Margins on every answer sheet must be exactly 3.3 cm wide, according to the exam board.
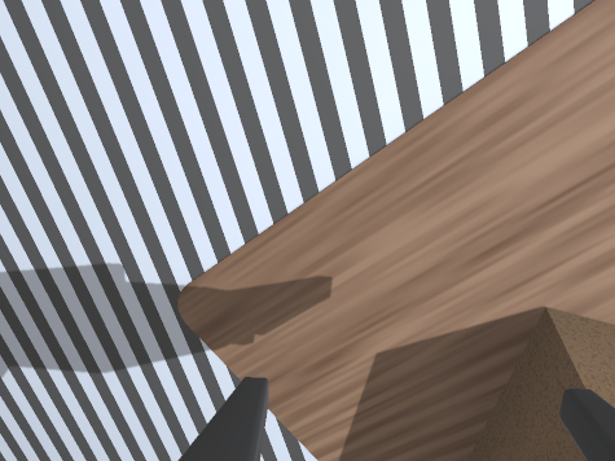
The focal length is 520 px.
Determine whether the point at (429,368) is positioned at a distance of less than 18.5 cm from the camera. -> no
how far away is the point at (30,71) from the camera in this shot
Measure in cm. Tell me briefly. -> The point at (30,71) is at a depth of 19 cm.
